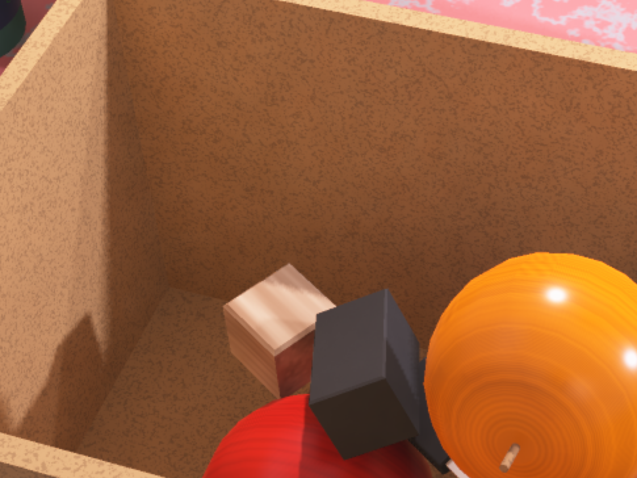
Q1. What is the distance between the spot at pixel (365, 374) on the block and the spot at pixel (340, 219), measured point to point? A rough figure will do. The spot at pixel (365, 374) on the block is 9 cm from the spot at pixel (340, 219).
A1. 9 cm

